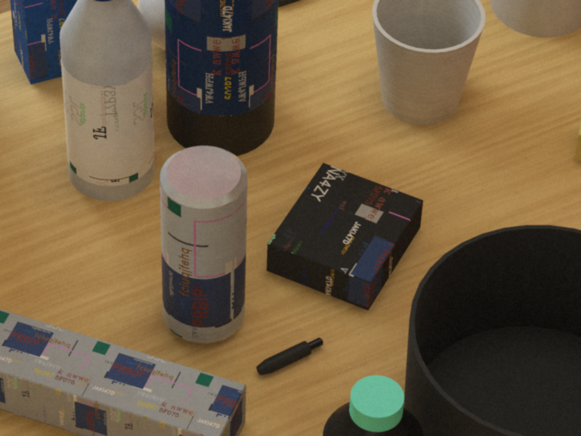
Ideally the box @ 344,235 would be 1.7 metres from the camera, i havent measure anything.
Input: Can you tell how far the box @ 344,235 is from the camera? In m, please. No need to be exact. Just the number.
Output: 1.4
